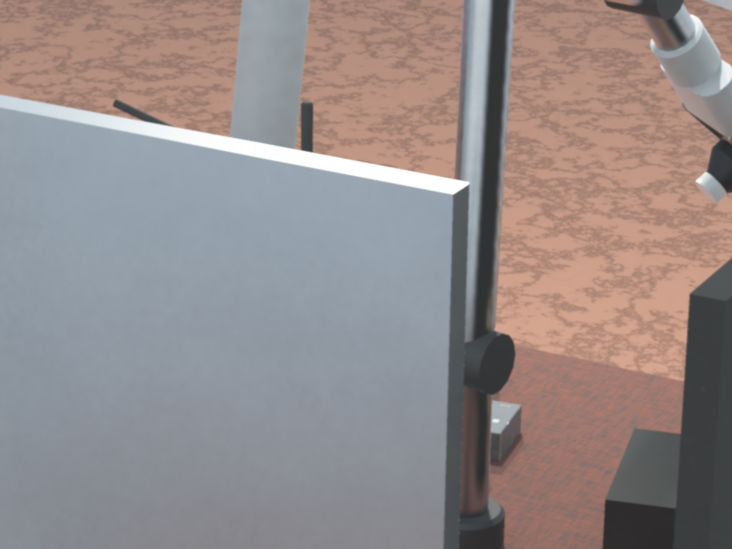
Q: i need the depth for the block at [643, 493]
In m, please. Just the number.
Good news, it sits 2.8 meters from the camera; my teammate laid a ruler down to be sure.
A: 2.8
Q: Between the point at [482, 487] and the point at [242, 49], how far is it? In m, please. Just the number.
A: 0.66
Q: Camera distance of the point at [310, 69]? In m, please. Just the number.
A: 7.83
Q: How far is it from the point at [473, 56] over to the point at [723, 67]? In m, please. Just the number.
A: 0.52
